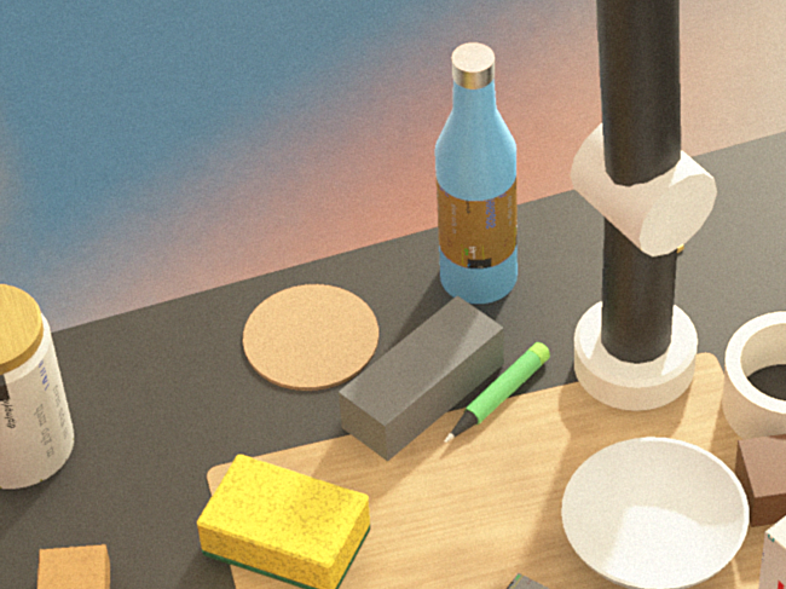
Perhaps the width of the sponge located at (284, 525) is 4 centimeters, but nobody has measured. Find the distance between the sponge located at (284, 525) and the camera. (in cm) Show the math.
True size ≈ 7.5 cm
Opposite edges: (266, 576), (300, 474)
Size in pixels = √((300 - 266)² + (576 - 474)²) = 108 px
Focal length ≈ 2420 px
Distance = focal length · true size / size in pixels = 2420 · 7.5 / 108 = 168.1 cm
